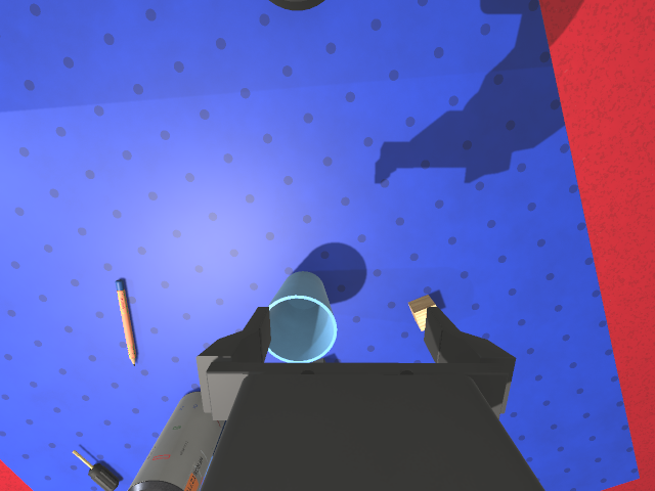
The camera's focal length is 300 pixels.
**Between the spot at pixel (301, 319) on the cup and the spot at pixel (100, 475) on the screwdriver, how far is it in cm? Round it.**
38

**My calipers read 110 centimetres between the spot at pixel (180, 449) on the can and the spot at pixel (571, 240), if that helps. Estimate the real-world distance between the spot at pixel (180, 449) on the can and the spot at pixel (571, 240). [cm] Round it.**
110

